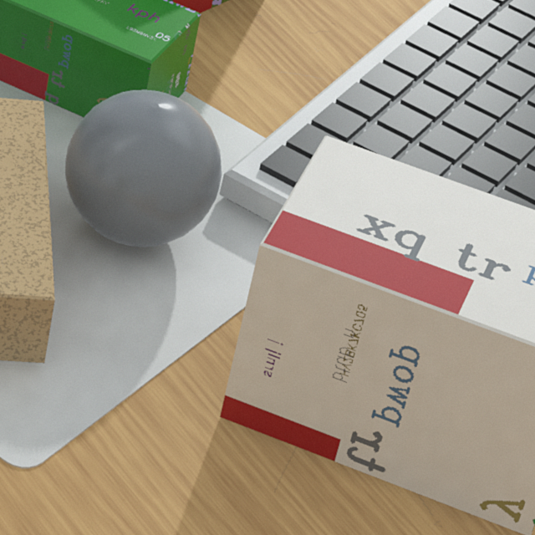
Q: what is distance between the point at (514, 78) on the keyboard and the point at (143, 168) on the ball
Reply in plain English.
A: As the crow flies, the point at (514, 78) on the keyboard to the point at (143, 168) on the ball is 8 inches.
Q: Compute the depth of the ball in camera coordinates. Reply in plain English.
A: The distance between the lens and the ball is 32.5 inches.
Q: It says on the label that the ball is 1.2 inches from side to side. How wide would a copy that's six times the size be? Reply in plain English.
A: That would be 7.2 inches.
